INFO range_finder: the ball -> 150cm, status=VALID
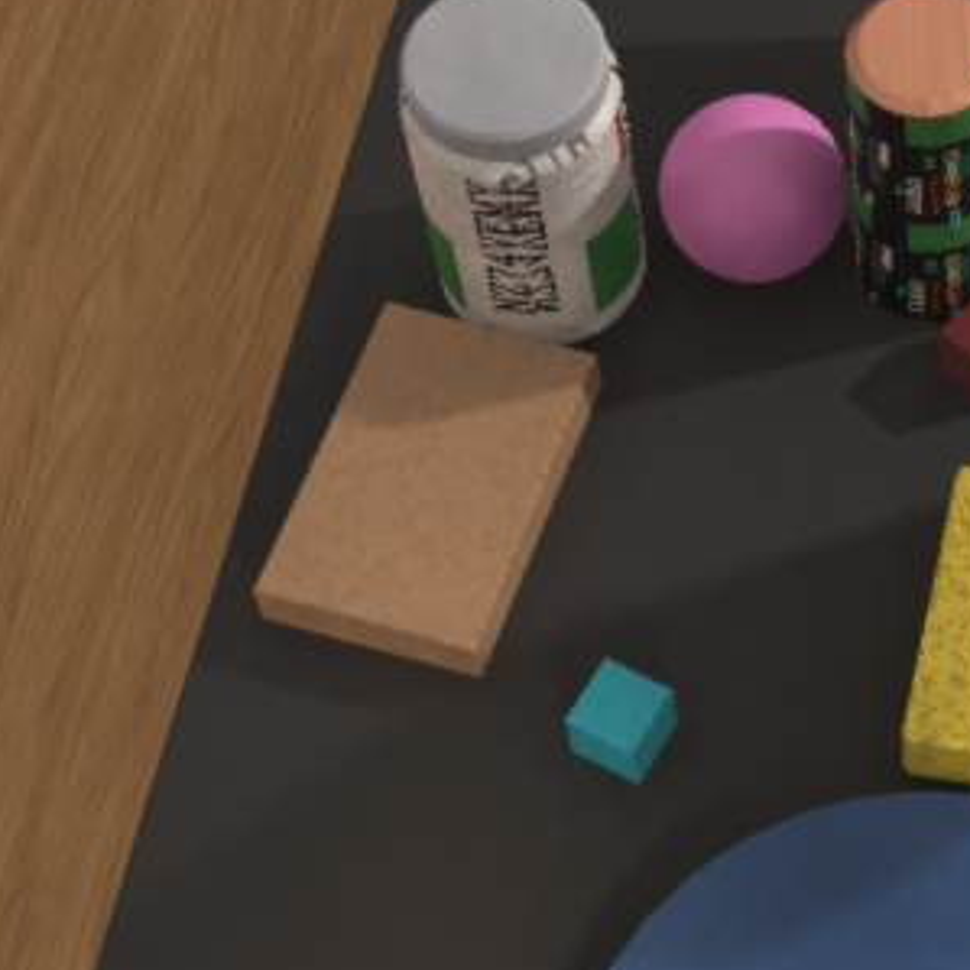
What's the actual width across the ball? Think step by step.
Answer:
Distance ~ 150.0 cm (your figure)
Endpoints: (660, 188), (845, 188)
Apparent size = 845 - 660 = 185 px
Focal length ~ 3280 px
True size = distance * apparent size / focal length = 150.0 * 185 / 3280 = 8.5 cm
